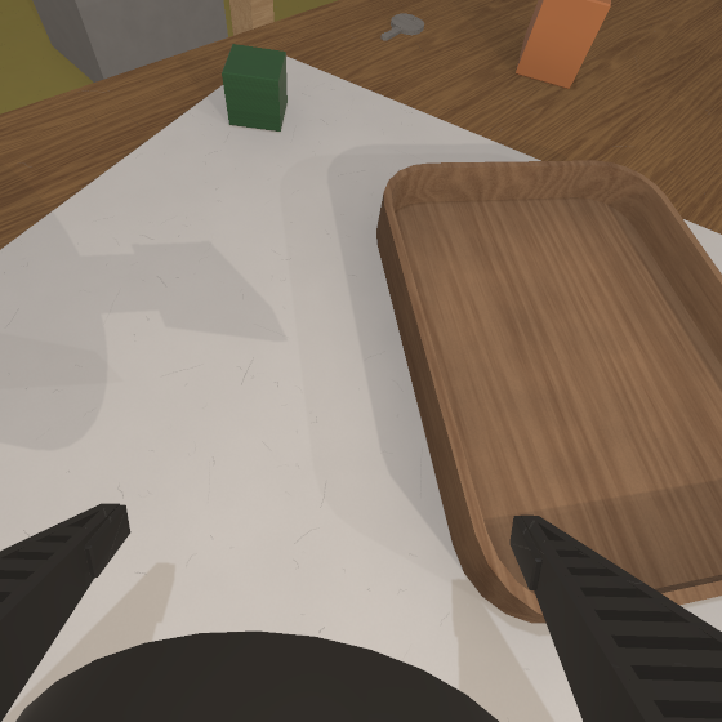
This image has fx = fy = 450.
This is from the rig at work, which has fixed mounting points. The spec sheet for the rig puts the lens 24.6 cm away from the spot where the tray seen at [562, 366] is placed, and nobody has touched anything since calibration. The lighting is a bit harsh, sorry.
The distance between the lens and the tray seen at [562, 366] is 24.6 cm.
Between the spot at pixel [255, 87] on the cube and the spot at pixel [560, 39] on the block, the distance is 26.2 cm.
